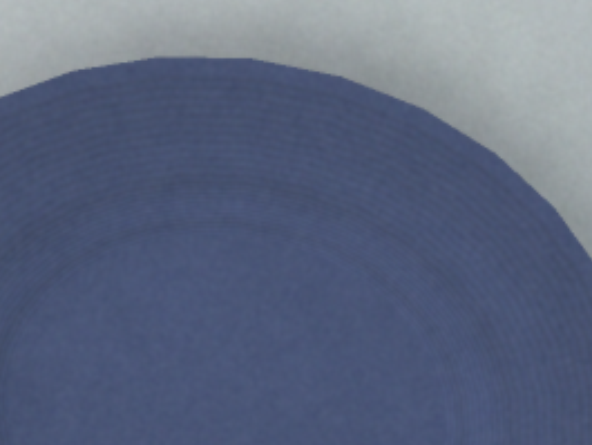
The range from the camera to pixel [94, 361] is 19.3 cm.
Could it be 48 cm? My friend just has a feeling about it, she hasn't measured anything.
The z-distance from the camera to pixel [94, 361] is 19.3 cm.
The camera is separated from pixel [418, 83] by 16.9 cm.
